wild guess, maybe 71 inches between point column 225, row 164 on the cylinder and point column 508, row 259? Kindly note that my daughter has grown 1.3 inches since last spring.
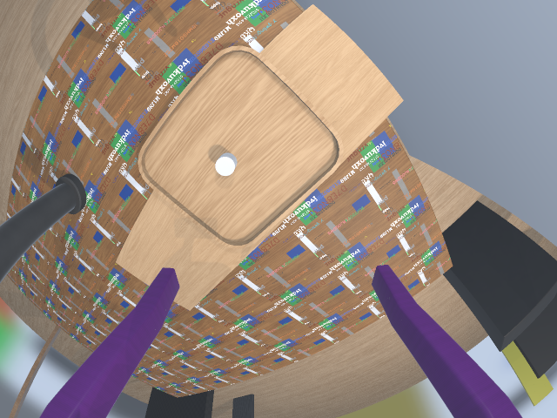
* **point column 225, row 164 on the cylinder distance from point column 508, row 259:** 57 inches.
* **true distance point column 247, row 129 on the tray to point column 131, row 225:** 12 inches.
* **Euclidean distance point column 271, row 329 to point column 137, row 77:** 26 inches.
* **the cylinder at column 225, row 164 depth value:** 14 inches.
